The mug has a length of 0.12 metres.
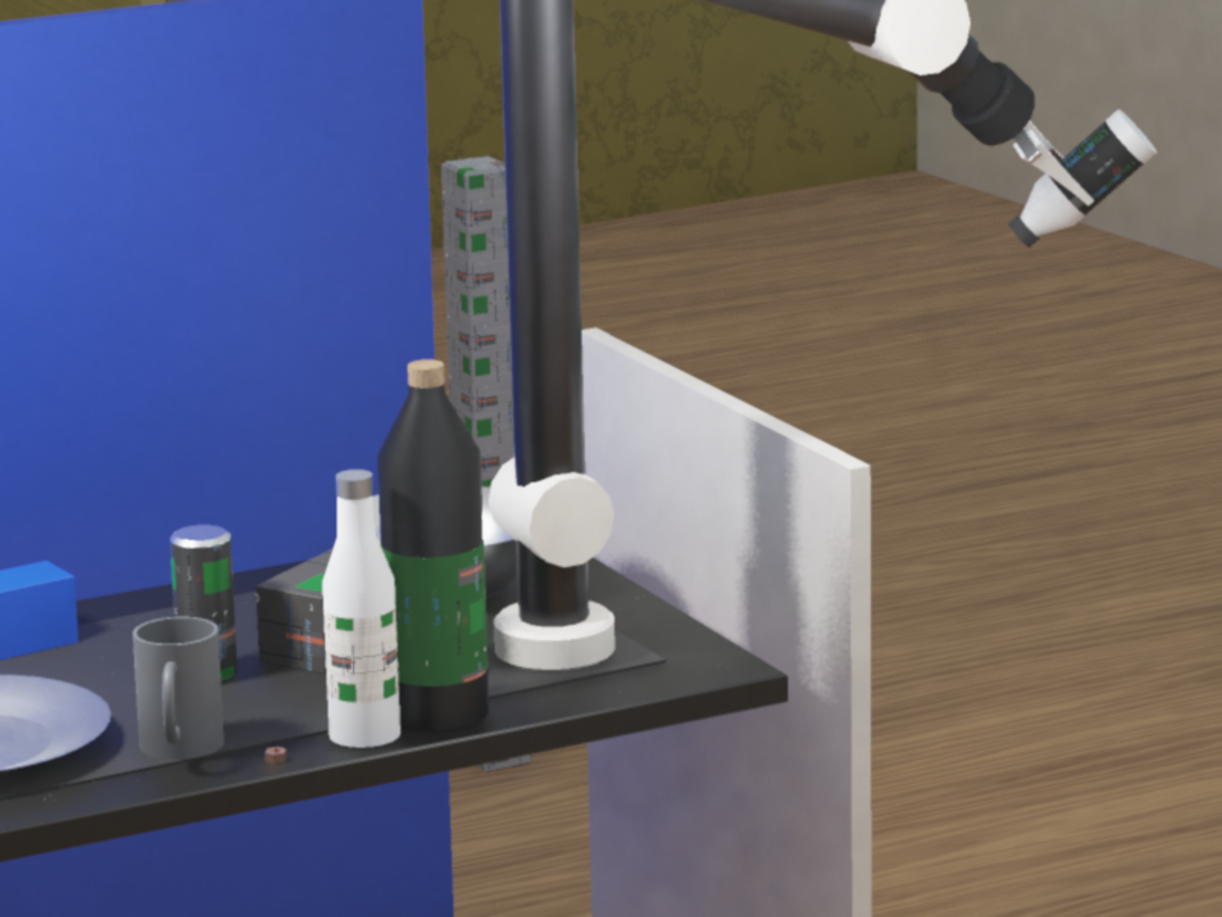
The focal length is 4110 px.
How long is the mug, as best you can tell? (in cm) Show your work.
True size = 12.0 cm (from the question)
So the length is 12.0 cm.
